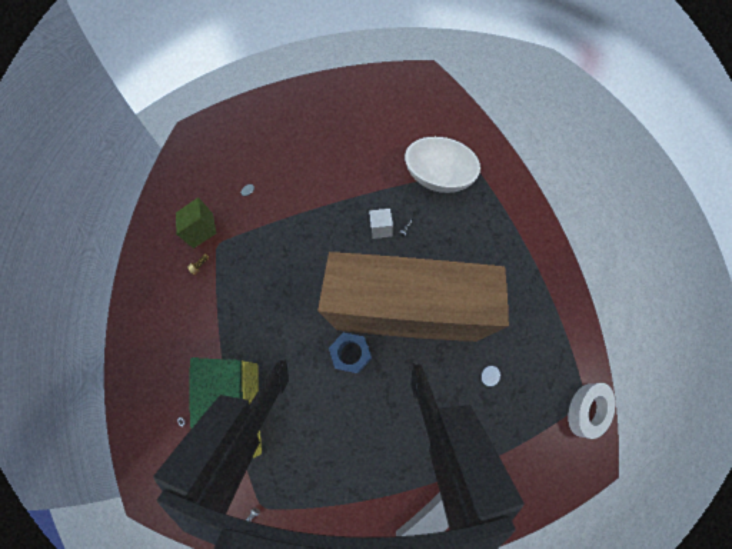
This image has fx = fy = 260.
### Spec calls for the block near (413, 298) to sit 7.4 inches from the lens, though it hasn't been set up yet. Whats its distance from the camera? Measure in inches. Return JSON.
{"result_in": 6.7}

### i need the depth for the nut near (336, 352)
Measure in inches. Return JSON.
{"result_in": 8.3}

